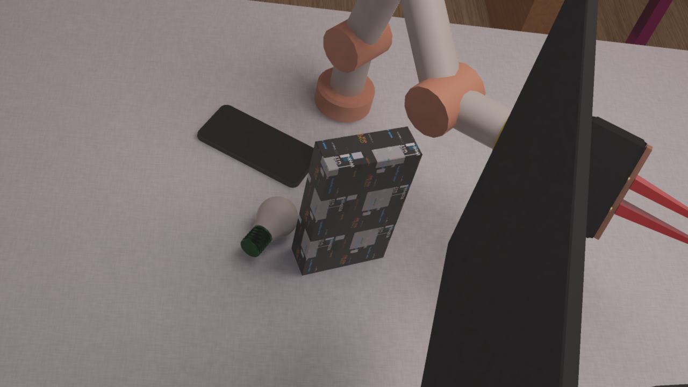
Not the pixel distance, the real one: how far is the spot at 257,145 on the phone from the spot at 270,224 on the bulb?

14.6 centimeters

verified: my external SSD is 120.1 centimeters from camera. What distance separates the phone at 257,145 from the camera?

101.9 centimeters

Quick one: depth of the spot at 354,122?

108.4 centimeters

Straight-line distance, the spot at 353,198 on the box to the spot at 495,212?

25 centimeters

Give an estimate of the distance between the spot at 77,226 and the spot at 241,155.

21.2 centimeters

